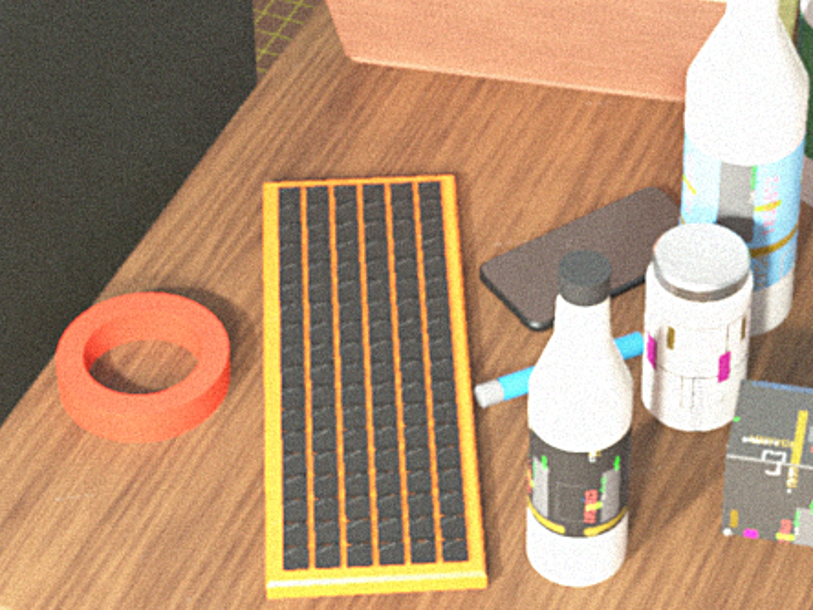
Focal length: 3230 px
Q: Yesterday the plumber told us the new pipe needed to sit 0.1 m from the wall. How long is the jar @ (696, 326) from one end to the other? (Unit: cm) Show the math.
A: Depth ≈ 200.7 cm
Endpoints: (693, 429), (702, 224)
Span in pixels = sqrt((702 - 693)^2 + (429 - 224)^2) = 205 px
True span = depth * span in pixels / focal length = 200.7 * 205 / 3230 = 12.7 cm
